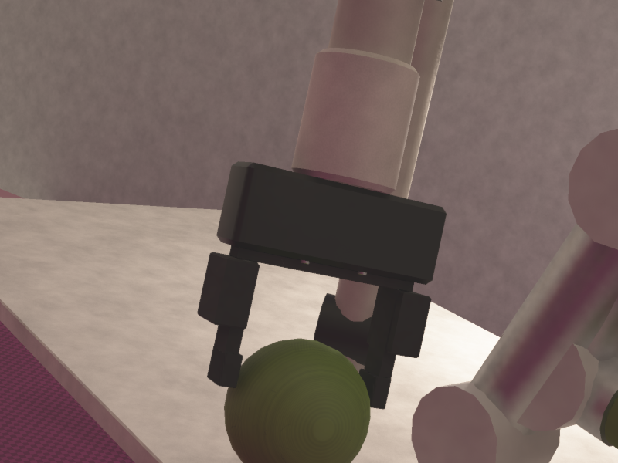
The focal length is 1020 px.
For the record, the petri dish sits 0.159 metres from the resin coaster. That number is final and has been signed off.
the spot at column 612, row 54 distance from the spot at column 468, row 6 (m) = 0.6
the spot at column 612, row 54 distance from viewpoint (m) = 3.651
